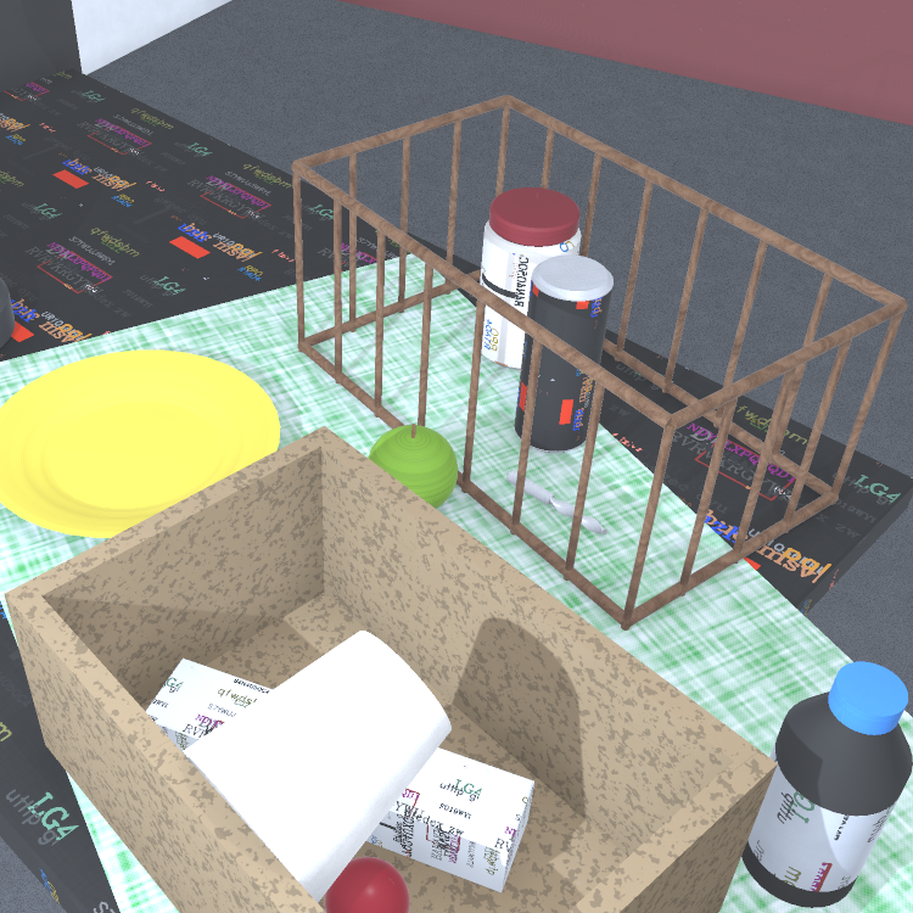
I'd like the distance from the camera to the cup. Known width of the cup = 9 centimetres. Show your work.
Real size = 9.0 cm (as stated)
Endpoints: (249, 827), (417, 677)
Apparent size = sqrt((417 - 249)^2 + (827 - 677)^2) = 225 px
Focal length ≈ 1190 px
Depth = focal length * real size / apparent size = 1190 * 9.0 / 225 = 47.6 cm
